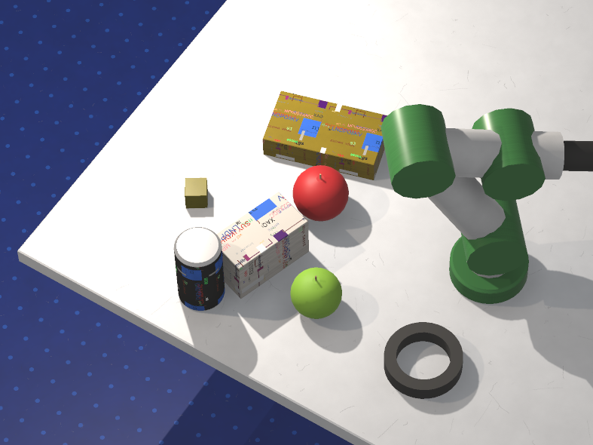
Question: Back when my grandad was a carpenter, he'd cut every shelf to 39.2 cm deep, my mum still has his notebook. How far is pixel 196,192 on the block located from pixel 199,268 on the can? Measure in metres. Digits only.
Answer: 0.2

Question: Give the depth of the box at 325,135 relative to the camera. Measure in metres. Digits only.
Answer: 3.82

